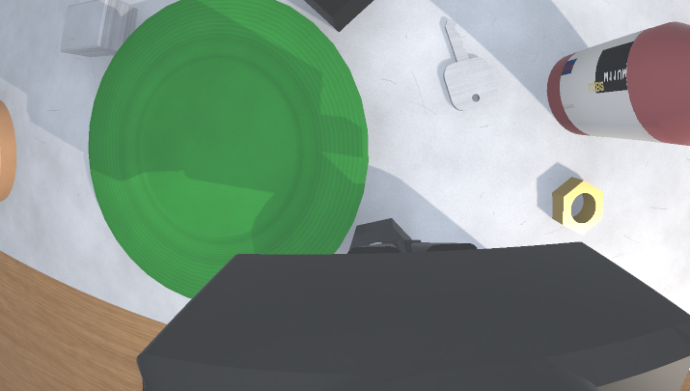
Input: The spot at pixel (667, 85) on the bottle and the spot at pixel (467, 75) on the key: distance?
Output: 98 mm
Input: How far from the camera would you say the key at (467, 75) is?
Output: 161 mm
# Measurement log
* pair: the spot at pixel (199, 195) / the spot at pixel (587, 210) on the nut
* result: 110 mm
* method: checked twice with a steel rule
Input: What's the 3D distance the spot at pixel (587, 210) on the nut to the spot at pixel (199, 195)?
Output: 110 mm
